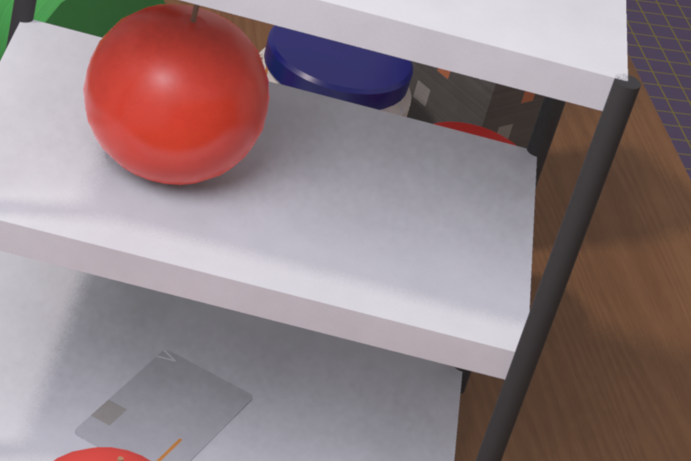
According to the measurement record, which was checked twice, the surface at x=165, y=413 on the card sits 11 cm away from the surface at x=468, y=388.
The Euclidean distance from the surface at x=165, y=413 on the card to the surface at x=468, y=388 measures 11 cm.
